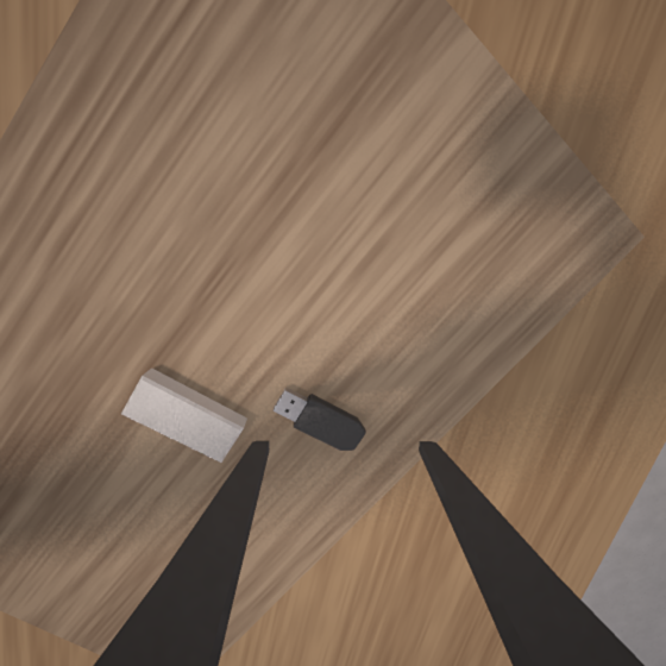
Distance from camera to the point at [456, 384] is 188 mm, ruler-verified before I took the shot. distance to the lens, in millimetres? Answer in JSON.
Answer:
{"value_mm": 188}
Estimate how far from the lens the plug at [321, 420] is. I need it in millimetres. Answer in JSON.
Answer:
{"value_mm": 179}
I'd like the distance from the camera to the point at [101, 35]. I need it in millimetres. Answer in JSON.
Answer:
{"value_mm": 137}
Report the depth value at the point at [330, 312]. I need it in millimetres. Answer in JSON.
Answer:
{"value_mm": 173}
